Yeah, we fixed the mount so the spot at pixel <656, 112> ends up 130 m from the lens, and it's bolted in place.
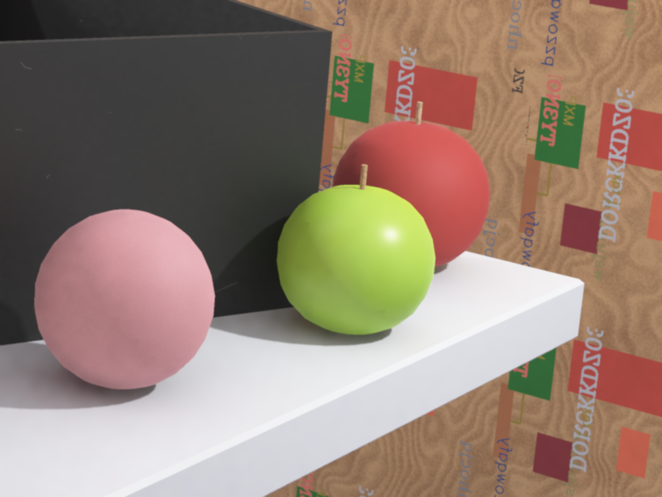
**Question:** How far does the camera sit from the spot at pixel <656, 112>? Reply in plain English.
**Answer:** I think there's been a mix-up: it looks like 129.9 cm, not 130 m.

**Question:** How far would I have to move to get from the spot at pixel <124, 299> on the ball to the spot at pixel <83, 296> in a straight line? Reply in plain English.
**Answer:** About 1.5 cm apart.

